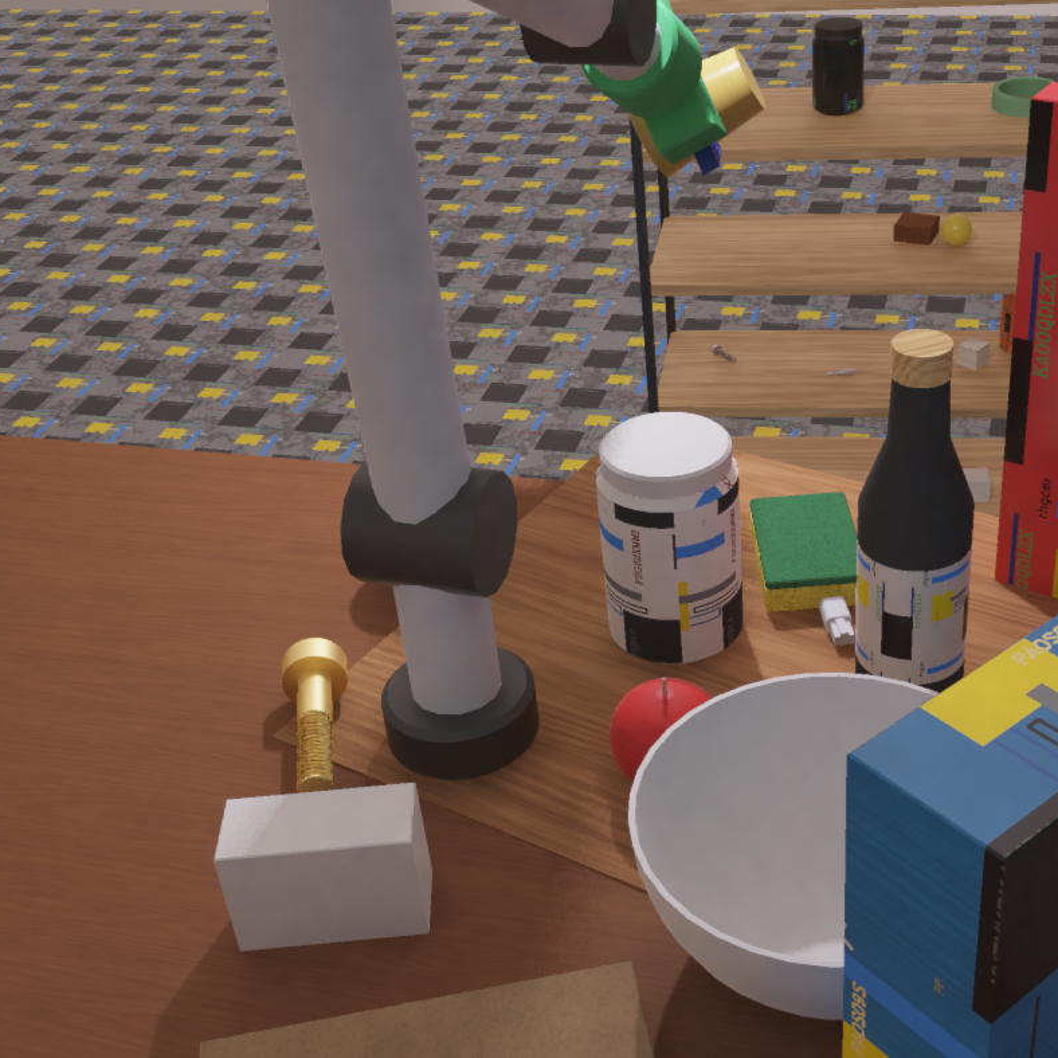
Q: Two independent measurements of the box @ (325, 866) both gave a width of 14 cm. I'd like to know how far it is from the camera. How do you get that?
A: Physical size ≈ 14.0 cm (given)
Opposite edges: (219, 876), (429, 857)
Apparent size = √((429 − 219)² + (876 − 857)²) = 211 px
Focal length ≈ 1590 px
Distance = focal length × physical size ÷ apparent size = 1590 × 14.0 ÷ 211 = 105.5 cm
